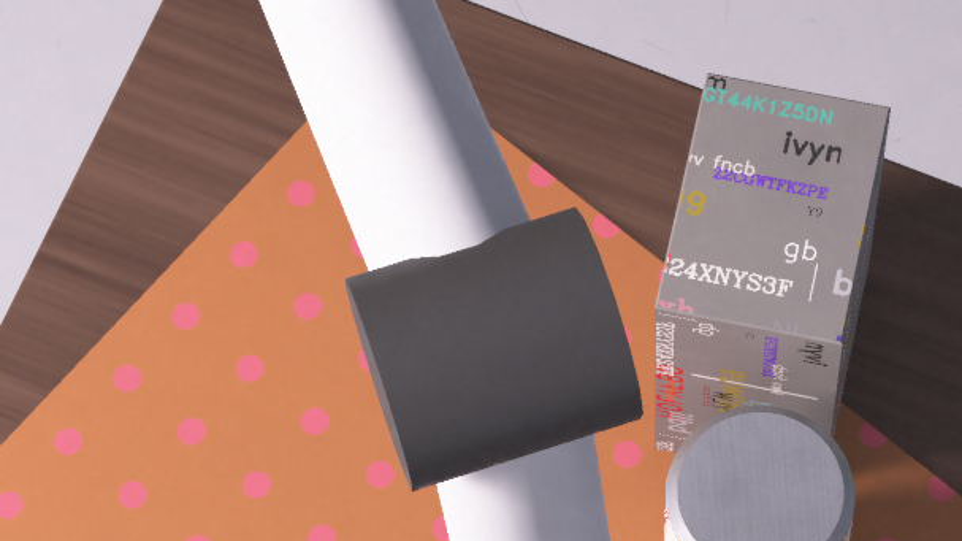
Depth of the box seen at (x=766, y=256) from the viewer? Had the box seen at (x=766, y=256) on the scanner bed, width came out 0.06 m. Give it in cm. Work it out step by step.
Real size = 6.0 cm (your figure)
Edges: (666, 256), (860, 295)
Apparent size = √((860 − 666)² + (295 − 256)²) = 198 px
Focal length ≈ 3830 px
Distance from the camera = focal length × real size / apparent size = 3830 × 6.0 / 198 = 116.1 cm
